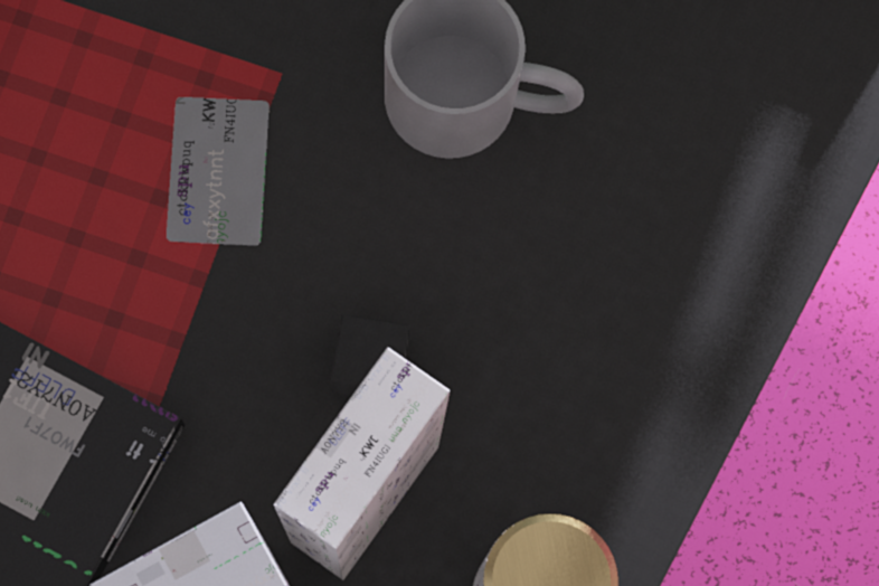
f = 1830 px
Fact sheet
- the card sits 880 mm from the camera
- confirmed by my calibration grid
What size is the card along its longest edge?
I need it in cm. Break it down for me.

Depth ≈ 88.0 cm (your figure)
Endpoints: (213, 242), (222, 99)
Apparent size = √((222 - 213)² + (242 - 99)²) = 143 px
Physical size = depth · apparent size / focal length = 88.0 · 143 / 1830 = 6.9 cm
